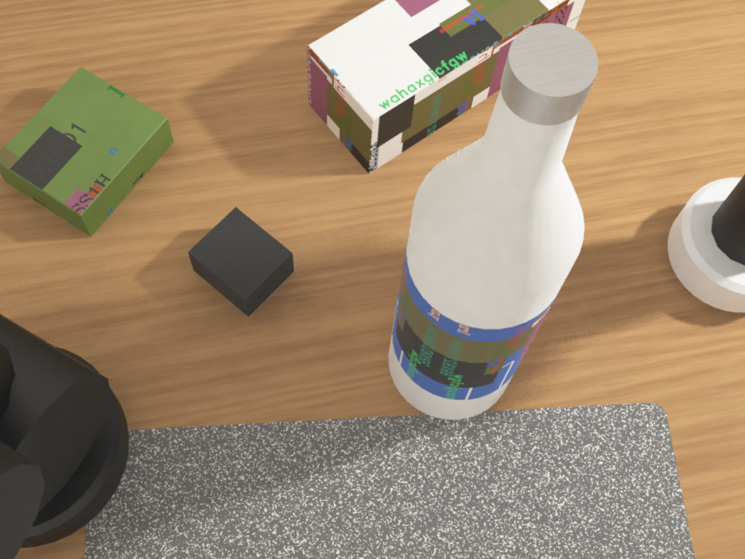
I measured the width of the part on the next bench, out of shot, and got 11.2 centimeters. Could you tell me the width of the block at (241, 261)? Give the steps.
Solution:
Depth ≈ 60.0 cm
Edge pixels: (209, 232), (275, 289)
Apparent span = √((275 - 209)² + (289 - 232)²) = 87 px
Focal length ≈ 970 px
True span = depth · apparent span / focal length = 60.0 · 87 / 970 = 5.4 cm
